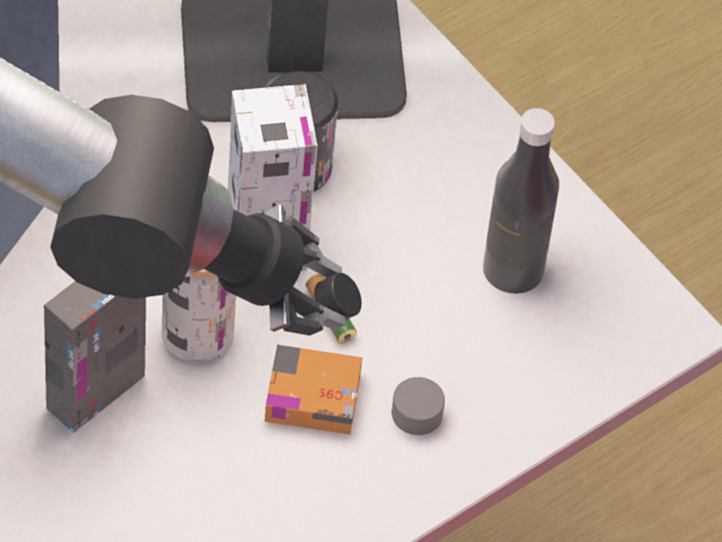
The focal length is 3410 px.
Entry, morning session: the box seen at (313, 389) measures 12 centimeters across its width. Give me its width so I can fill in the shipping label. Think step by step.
Actual span ≈ 12.0 cm (your figure)
So the width is 12.0 cm.
